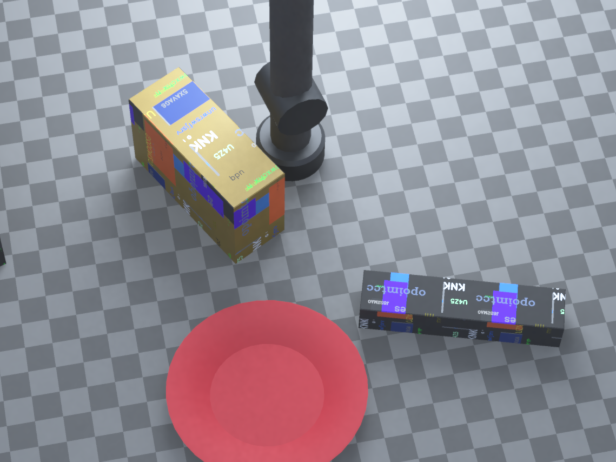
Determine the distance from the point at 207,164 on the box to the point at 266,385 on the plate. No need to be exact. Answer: It comes to 0.2 metres.
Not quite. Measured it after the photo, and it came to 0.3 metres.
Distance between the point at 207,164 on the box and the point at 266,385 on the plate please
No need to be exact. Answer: Straight line: 0.3 metres.
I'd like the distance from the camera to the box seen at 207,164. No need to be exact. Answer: That's 2.4 metres.
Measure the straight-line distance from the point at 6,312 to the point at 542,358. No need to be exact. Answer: 0.7 metres
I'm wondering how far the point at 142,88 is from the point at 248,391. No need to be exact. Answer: It comes to 0.5 metres.
